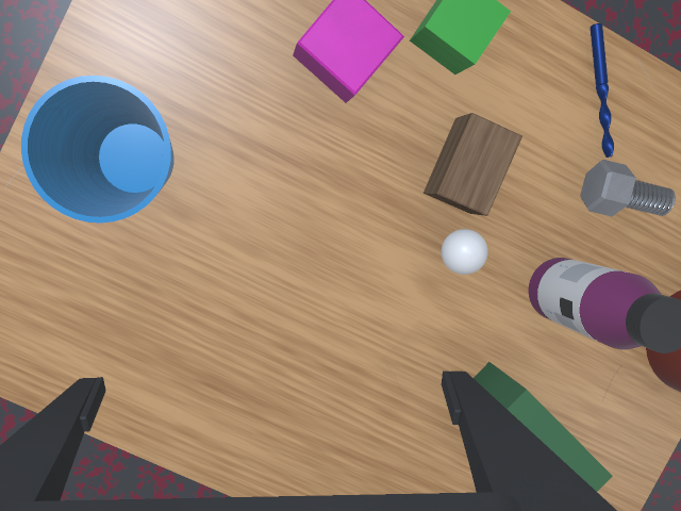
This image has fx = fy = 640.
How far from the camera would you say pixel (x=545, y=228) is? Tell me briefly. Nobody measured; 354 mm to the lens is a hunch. That's 455 mm.
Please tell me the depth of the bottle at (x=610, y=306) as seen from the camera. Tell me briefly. Somewhere near 366 mm.
